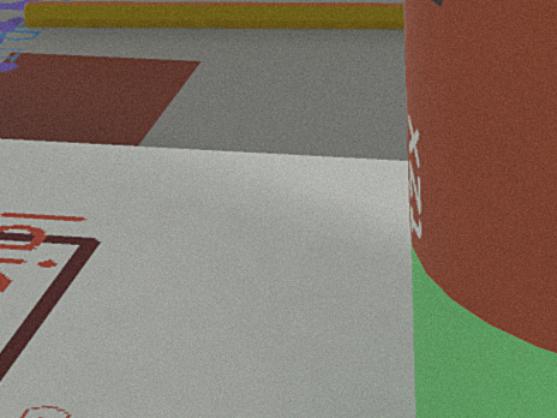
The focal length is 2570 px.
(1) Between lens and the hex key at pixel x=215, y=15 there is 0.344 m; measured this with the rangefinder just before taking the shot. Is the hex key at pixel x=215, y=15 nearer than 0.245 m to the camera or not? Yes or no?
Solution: no
